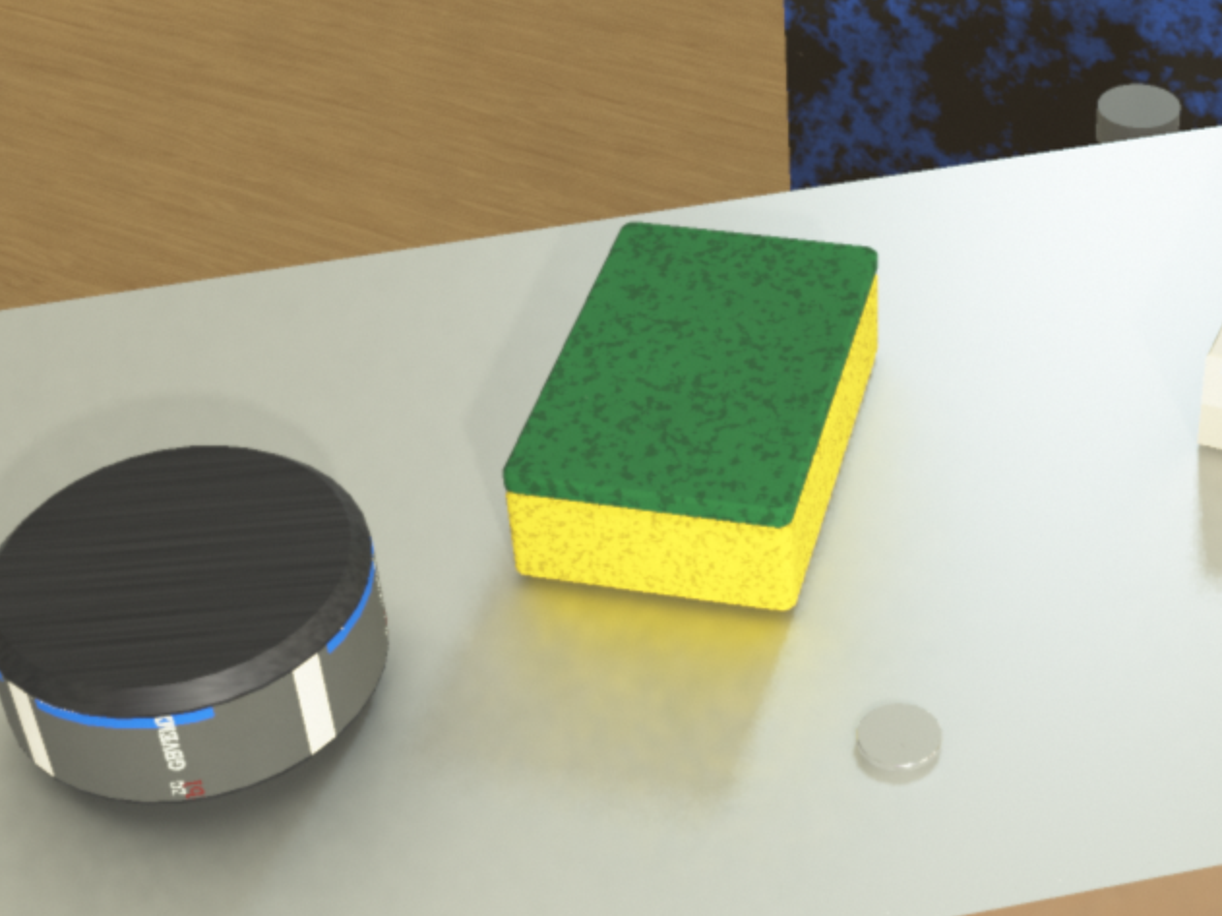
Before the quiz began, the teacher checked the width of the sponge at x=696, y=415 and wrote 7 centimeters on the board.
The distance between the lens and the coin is 48 centimeters.
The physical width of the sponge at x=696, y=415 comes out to 7 centimeters.
